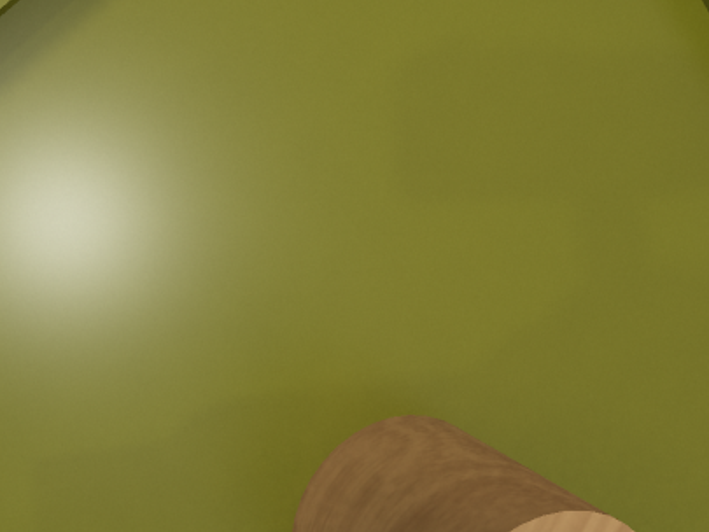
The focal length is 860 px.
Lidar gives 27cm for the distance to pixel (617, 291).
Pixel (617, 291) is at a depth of 27cm.
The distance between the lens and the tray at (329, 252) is 22.8cm.
